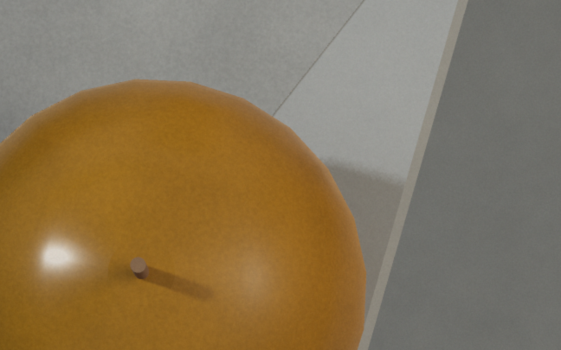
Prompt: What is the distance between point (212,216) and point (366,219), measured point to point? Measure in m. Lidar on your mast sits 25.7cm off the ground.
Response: 0.075

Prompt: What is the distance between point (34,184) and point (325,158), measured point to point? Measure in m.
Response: 0.084

